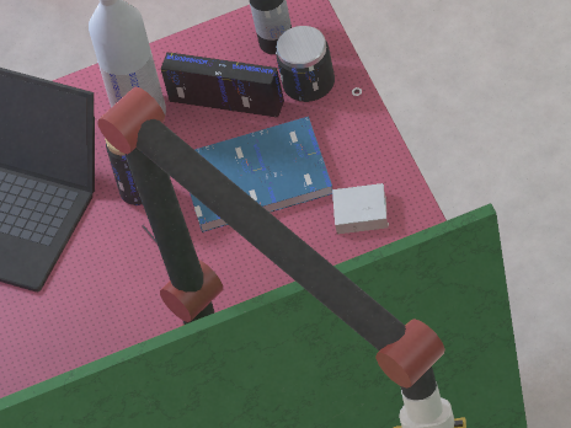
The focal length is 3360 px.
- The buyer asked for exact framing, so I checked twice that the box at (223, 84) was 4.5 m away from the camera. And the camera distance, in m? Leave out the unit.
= 4.5
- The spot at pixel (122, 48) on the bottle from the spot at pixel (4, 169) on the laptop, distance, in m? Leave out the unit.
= 0.26
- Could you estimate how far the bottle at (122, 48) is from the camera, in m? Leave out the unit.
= 4.4
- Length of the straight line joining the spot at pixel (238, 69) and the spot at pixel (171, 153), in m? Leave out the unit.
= 0.57
